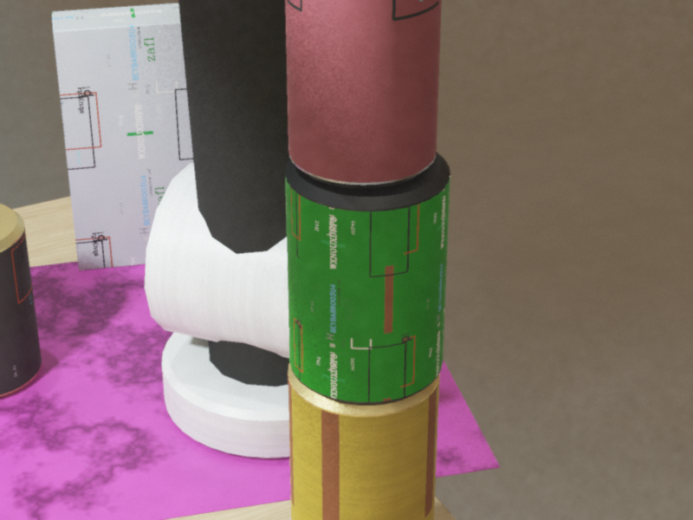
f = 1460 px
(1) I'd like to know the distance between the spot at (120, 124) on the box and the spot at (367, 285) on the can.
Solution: 422mm
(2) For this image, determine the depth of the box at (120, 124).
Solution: 1018mm
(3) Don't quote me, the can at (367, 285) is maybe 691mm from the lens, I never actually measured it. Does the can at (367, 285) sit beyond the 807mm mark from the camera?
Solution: nope
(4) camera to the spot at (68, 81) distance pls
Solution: 994mm
